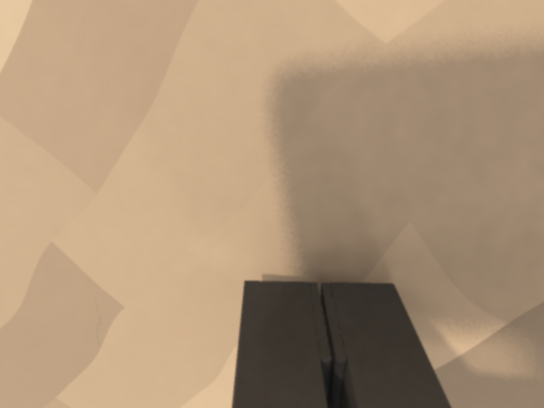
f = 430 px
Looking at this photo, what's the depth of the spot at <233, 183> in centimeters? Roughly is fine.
8 cm
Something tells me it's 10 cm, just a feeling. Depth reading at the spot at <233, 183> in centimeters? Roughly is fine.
8 cm
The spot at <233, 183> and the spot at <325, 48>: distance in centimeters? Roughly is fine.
3 cm
